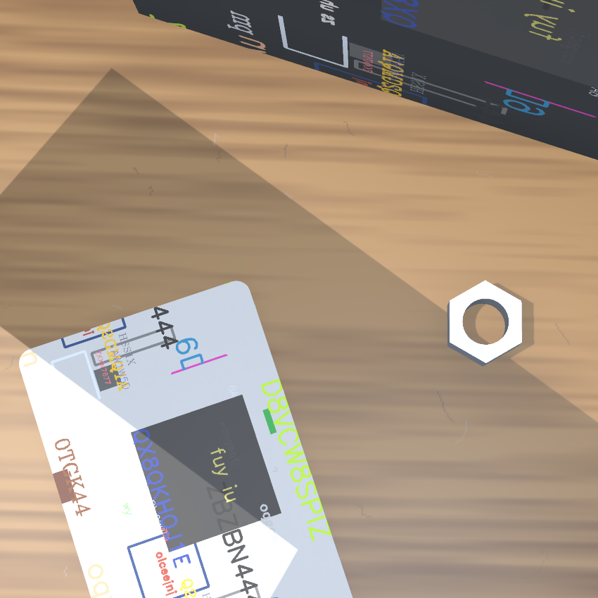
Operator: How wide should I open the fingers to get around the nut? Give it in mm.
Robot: 16
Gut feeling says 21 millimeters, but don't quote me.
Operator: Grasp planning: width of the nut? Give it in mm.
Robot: 16
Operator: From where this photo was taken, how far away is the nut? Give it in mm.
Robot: 306
